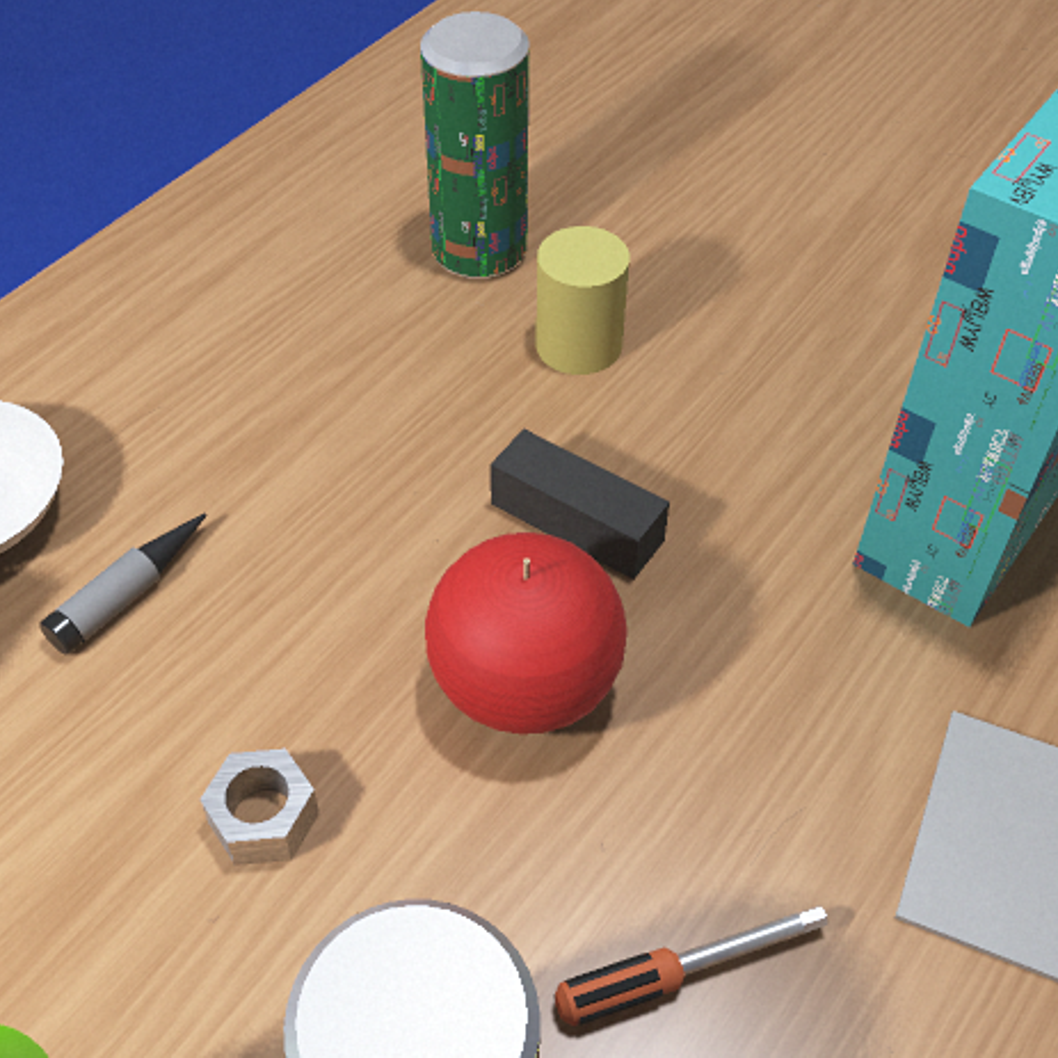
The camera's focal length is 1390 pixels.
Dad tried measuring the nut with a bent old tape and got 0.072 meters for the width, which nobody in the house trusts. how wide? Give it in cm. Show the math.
Depth ≈ 54.0 cm
Opposite edges: (218, 834), (304, 777)
Apparent size = √((304 − 218)² + (834 − 777)²) = 103 px
Actual size = depth × apparent size ÷ focal length = 54.0 × 103 ÷ 1390 = 4.0 cm
